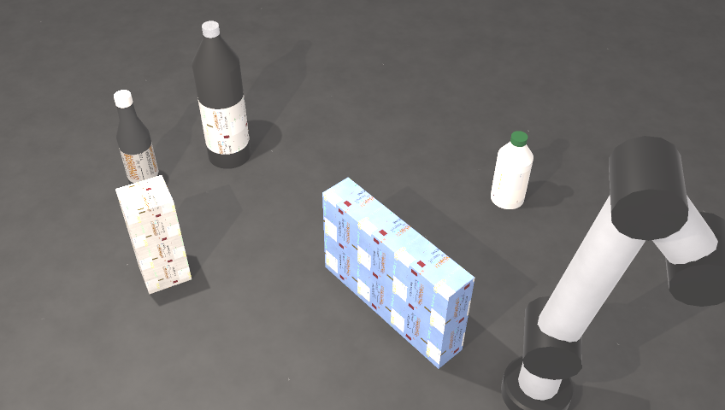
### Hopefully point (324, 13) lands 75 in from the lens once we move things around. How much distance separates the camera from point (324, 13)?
Relative to the camera, point (324, 13) sits at a depth of 79.1 in.

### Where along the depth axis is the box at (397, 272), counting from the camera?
Relative to the camera, the box at (397, 272) sits at a depth of 48.3 in.

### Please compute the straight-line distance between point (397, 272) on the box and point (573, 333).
The Euclidean distance from point (397, 272) on the box to point (573, 333) measures 11.3 in.

